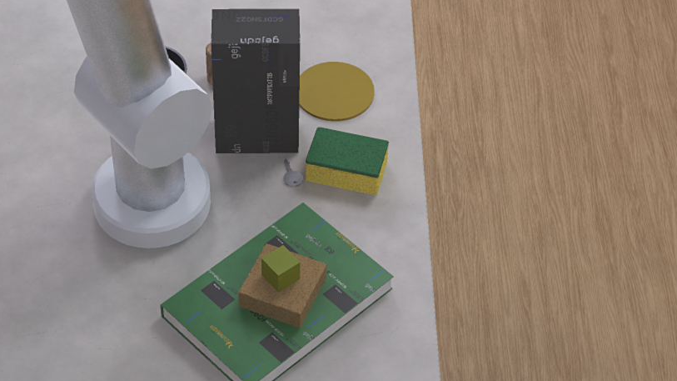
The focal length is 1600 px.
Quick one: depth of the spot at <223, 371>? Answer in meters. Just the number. 1.72
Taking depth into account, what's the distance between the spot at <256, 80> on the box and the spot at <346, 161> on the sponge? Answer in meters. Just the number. 0.14
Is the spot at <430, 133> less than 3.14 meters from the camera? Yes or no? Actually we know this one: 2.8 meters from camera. yes
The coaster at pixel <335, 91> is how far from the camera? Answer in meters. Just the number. 1.97
